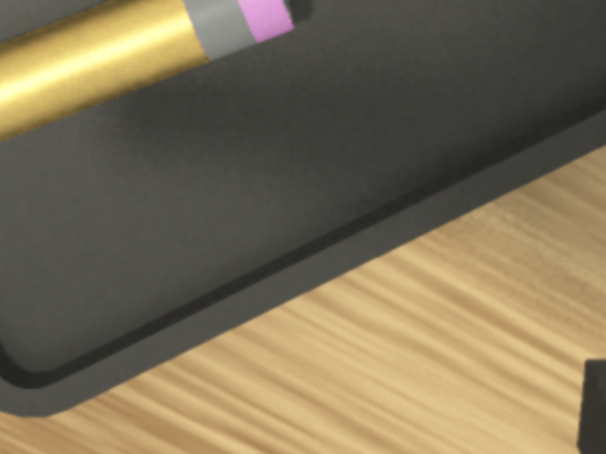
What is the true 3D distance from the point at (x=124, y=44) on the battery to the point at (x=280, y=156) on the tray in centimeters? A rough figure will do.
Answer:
5
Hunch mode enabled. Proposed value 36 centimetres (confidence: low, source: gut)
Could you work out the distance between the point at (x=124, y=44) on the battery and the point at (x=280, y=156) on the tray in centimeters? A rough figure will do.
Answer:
5
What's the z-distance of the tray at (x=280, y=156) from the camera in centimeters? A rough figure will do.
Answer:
27
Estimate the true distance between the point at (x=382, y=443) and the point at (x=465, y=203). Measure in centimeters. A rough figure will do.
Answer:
7
